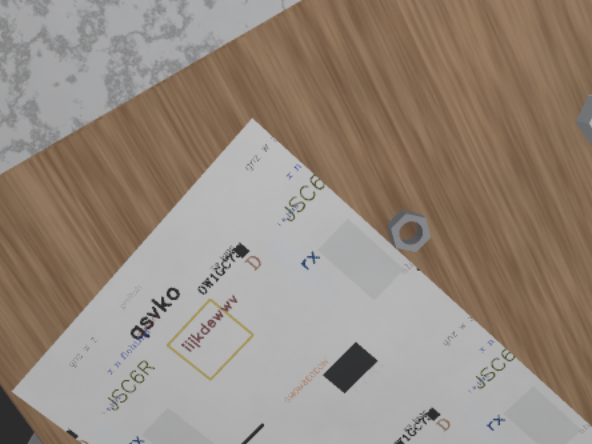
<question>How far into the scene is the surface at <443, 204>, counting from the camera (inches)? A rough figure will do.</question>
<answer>13 inches.</answer>
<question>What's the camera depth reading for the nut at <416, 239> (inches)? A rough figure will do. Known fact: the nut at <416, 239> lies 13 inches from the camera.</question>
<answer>13 inches.</answer>
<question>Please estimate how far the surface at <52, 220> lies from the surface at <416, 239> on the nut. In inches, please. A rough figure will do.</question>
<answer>8 inches.</answer>
